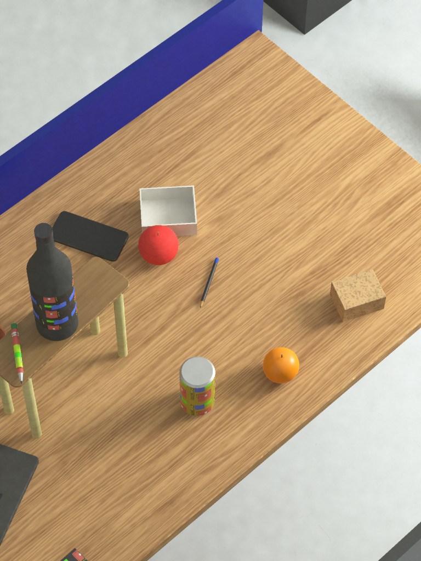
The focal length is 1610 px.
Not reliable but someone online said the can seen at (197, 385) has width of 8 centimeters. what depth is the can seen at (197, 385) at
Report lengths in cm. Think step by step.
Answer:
True size ≈ 6.4 cm
Endpoints: (180, 386), (214, 386)
Size in the image = 214 − 180 = 34 px
Distance from the camera = focal length × true size ÷ size in the image = 1610 × 6.4 ÷ 34 = 303.1 cm
